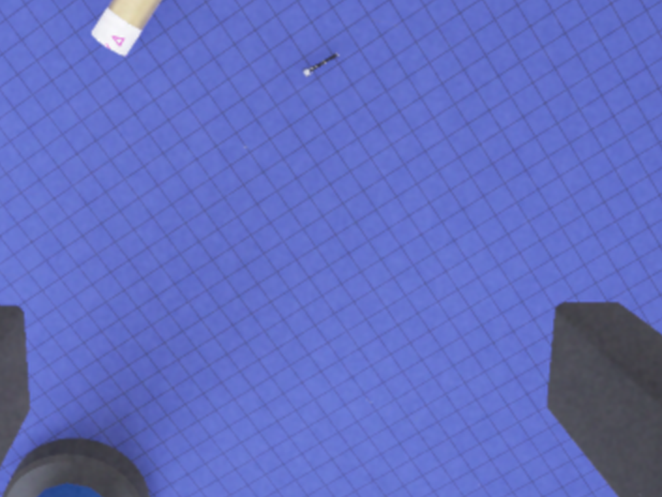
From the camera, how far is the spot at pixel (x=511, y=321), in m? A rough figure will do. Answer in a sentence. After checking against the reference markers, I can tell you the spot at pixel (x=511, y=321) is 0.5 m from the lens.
The answer is 0.5 m.
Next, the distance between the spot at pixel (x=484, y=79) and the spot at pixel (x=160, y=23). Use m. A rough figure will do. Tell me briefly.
Straight line: 0.19 m.
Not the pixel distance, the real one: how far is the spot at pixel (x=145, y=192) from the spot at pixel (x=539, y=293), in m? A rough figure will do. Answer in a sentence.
It comes to 0.25 m.
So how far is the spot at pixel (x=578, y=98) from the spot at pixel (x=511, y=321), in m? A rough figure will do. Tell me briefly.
0.14 m
